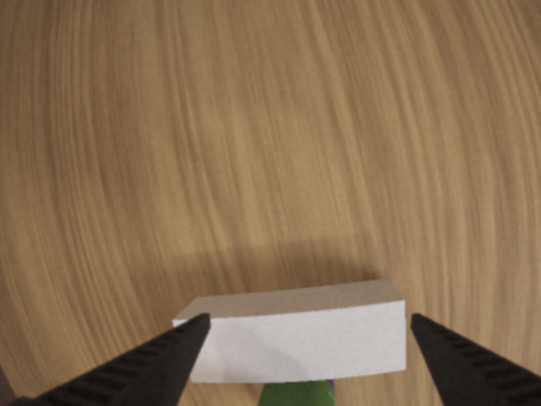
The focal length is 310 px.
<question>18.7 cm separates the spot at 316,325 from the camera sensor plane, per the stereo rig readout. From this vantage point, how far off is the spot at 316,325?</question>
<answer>18.7 cm</answer>
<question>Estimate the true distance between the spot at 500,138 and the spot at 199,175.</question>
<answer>25.5 cm</answer>
